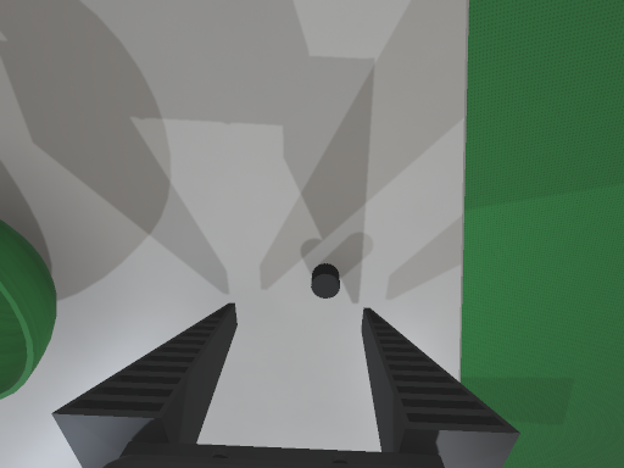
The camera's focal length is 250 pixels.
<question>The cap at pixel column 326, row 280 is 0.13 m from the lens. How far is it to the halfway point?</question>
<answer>0.065 m</answer>
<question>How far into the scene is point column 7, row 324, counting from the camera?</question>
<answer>~0.157 m</answer>
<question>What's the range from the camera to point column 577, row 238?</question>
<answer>~0.969 m</answer>
